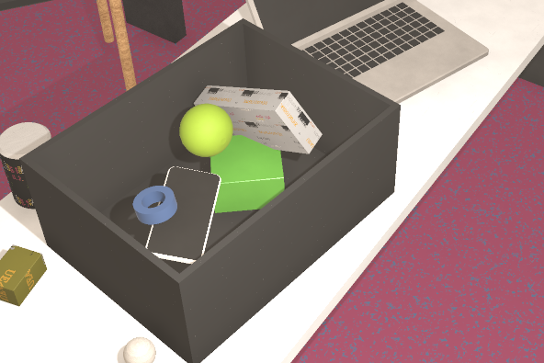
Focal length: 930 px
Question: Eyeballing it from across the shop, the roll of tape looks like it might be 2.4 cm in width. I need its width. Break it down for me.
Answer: Distance from the camera ≈ 120.6 cm
Endpoints: (135, 211), (175, 198)
Span in the image = √((175 - 135)² + (211 - 198)²) = 42 px
Physical span = distance from the camera · span in the image / focal length = 120.6 · 42 / 930 = 5.4 cm
